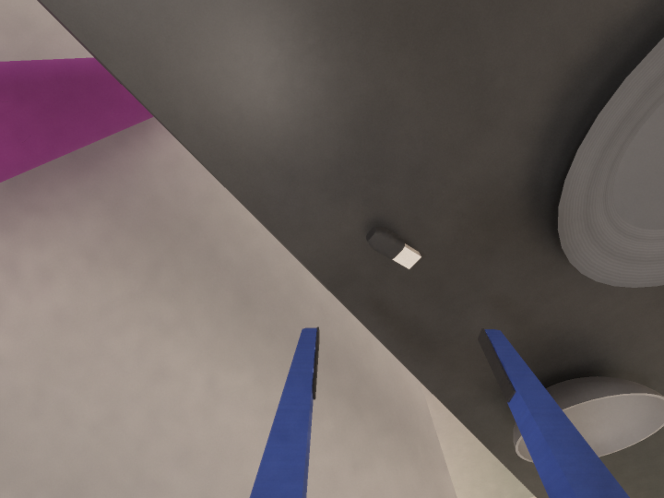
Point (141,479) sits 0.285 m from the camera.
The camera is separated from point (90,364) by 0.299 m.
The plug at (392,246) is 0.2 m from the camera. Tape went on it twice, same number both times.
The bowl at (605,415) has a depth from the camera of 0.353 m.
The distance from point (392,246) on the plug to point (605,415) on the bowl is 0.382 m.
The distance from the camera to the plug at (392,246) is 0.2 m.
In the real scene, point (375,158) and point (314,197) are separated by 0.046 m, point to point.
